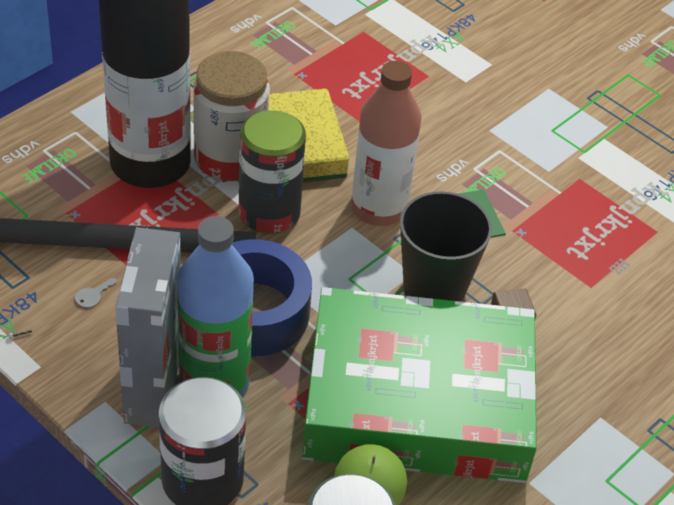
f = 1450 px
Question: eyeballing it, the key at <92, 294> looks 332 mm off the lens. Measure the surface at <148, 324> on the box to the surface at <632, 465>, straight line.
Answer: 475 mm or so.

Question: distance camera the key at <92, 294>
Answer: 1451 mm.

